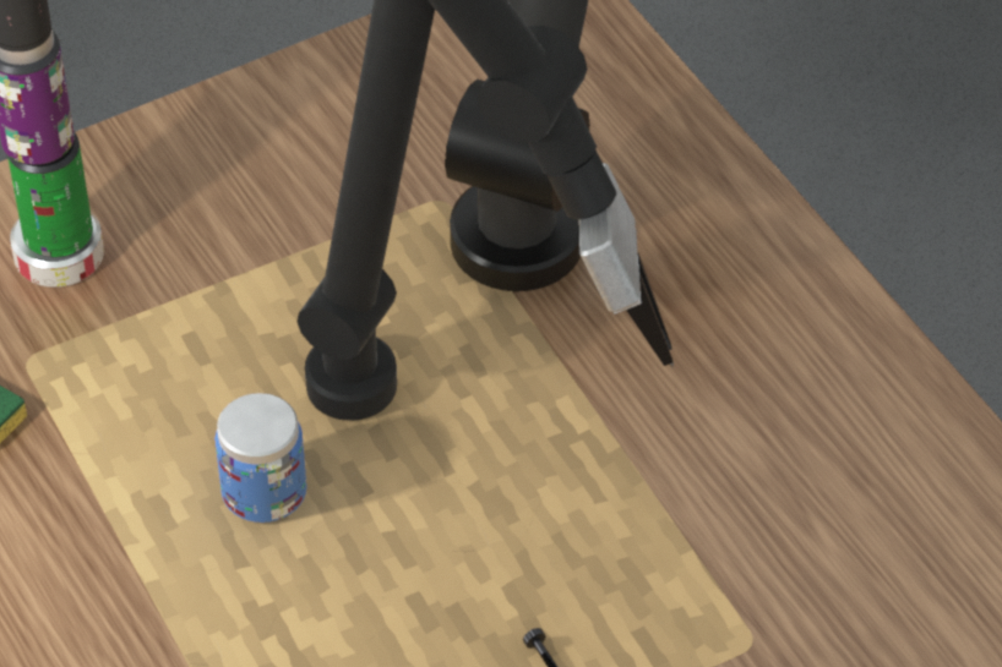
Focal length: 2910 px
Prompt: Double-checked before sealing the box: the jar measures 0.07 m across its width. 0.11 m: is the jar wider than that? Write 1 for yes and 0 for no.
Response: 0

